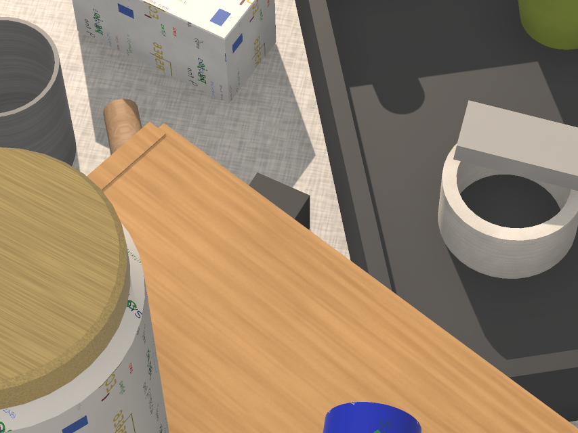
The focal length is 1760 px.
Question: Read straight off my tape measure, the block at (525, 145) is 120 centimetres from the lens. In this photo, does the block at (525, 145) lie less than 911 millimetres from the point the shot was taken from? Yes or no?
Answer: no

